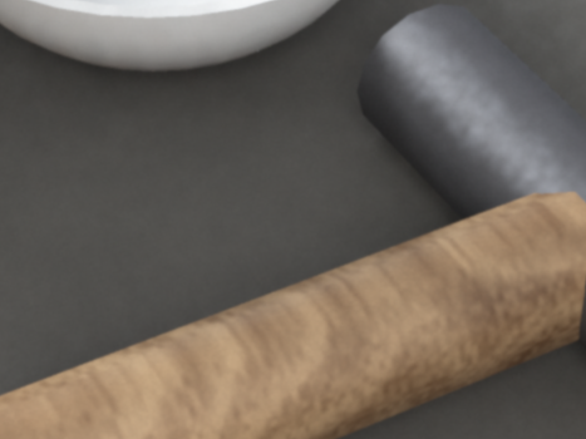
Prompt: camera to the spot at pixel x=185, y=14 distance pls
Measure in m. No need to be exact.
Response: The spot at pixel x=185, y=14 has a depth from the camera of 0.4 meters.

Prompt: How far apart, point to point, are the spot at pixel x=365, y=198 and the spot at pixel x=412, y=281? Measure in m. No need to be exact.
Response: In the real scene, the spot at pixel x=365, y=198 and the spot at pixel x=412, y=281 are separated by 0.06 meters, point to point.

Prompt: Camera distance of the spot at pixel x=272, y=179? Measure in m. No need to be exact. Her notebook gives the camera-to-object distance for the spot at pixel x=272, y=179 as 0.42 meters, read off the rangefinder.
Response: The distance between the lens and the spot at pixel x=272, y=179 is 0.42 meters.

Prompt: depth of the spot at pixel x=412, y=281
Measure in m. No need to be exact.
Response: The scene depth at the spot at pixel x=412, y=281 is 0.36 meters.

